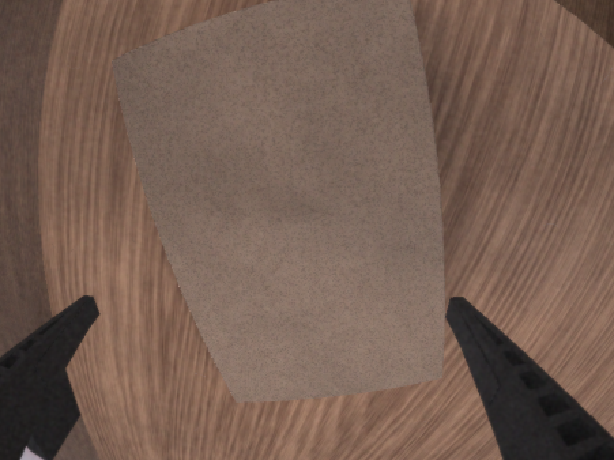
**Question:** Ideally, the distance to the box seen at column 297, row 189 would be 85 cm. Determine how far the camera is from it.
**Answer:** 13.8 cm

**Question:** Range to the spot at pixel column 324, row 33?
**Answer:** 11.3 cm

